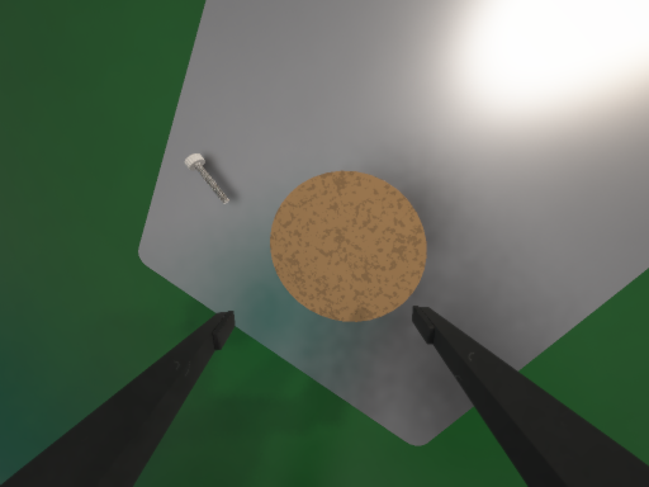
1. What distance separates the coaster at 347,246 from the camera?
161 mm
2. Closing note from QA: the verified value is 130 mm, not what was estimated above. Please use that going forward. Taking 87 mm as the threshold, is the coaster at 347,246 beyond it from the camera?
Yes
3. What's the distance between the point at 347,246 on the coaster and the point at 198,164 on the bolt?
92 mm
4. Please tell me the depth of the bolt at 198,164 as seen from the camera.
135 mm
